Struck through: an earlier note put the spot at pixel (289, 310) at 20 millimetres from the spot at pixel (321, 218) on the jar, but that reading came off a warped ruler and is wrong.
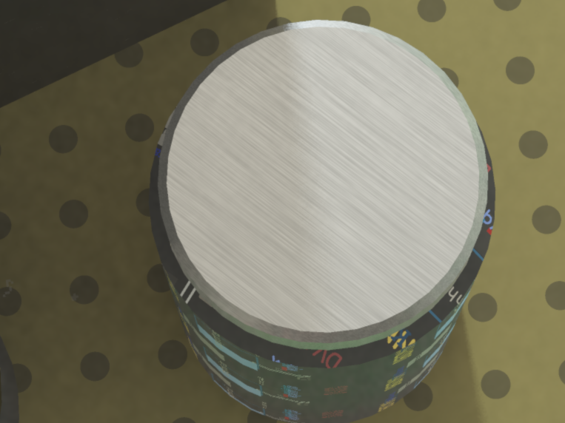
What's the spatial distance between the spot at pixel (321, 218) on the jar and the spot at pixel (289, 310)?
The vector from the spot at pixel (321, 218) on the jar to the spot at pixel (289, 310) has a length of 21 millimetres.
